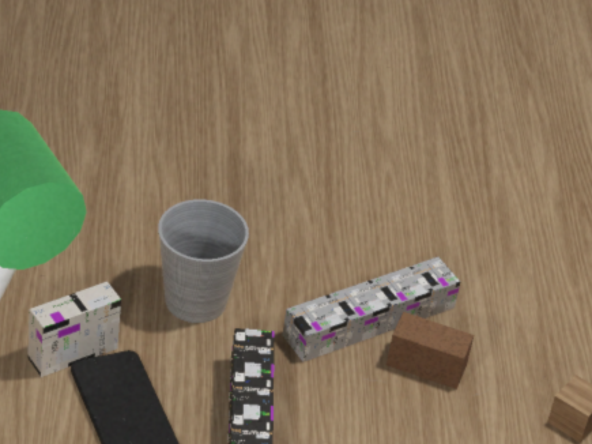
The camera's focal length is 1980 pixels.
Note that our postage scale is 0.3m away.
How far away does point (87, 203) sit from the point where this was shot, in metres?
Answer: 2.14
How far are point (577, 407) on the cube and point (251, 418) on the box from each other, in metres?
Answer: 0.32
